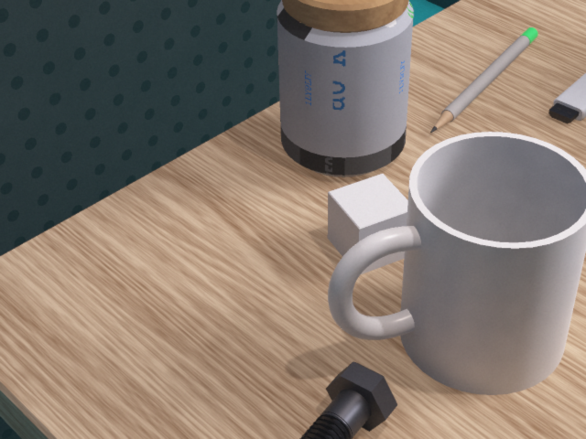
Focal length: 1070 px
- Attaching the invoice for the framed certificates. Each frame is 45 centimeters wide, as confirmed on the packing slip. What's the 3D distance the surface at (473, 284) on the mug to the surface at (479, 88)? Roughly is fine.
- 23 centimeters.
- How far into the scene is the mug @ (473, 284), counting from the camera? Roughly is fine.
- 41 centimeters.
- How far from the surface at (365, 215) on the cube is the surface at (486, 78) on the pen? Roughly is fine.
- 17 centimeters.
